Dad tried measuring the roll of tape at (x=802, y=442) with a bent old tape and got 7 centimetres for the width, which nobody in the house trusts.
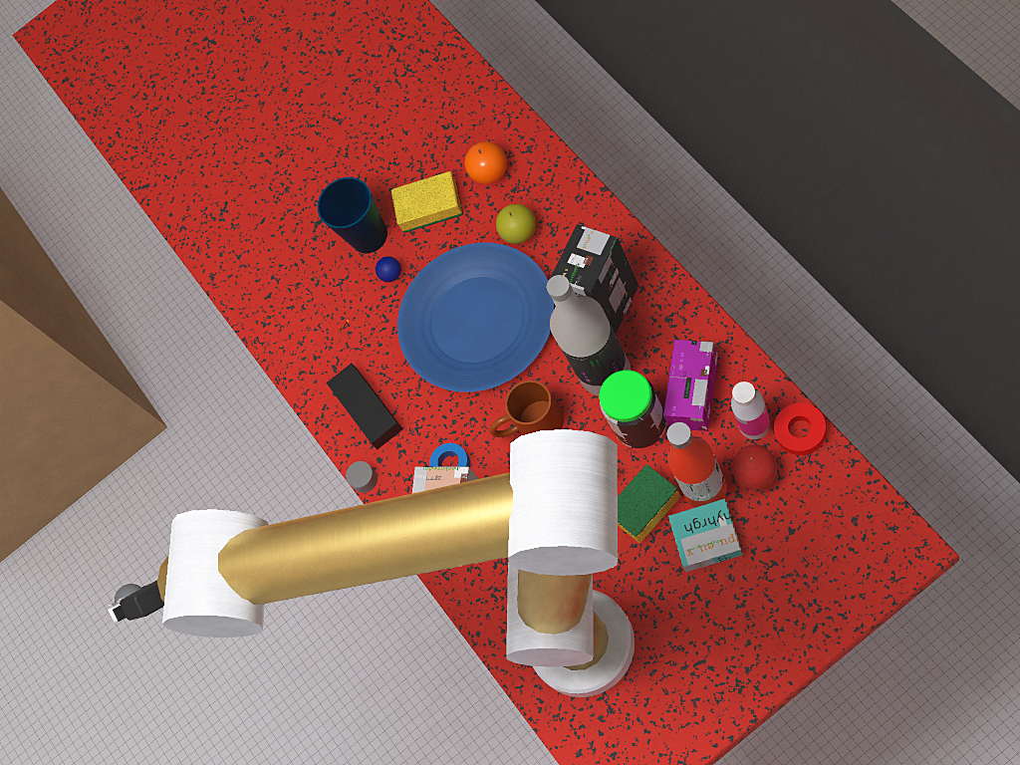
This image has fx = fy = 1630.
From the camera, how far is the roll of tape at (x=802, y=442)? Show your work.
Physical span: about 7.0 cm
Edges: (774, 428), (826, 428)
Span in the image = 826 - 774 = 52 px
Distance from the camera = focal length * physical span / span in the image = 1630 * 7.0 / 52 = 219.4 cm
